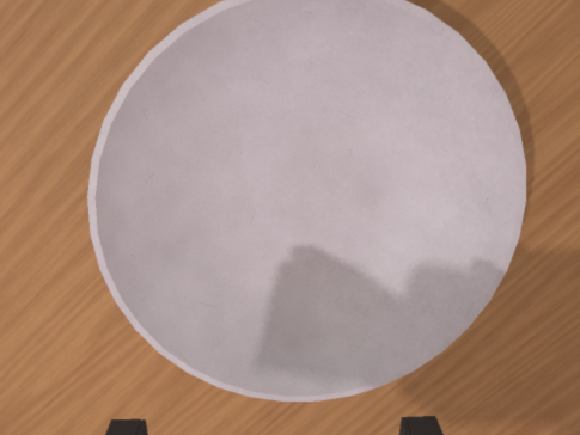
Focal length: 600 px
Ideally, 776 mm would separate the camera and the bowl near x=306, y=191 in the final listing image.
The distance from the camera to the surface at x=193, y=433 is 327 mm.
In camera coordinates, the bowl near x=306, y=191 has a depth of 284 mm.
